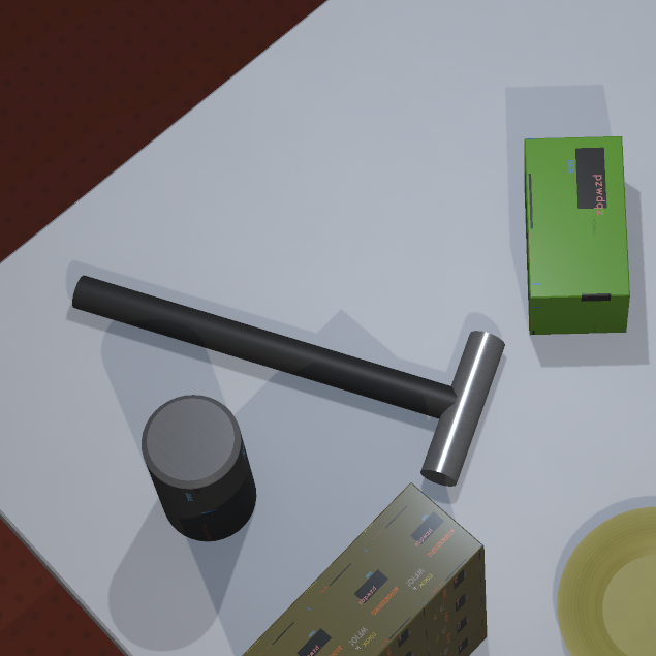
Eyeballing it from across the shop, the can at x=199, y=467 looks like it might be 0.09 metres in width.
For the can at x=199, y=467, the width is 0.06 metres.
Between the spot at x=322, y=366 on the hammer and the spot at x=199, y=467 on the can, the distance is 0.16 metres.
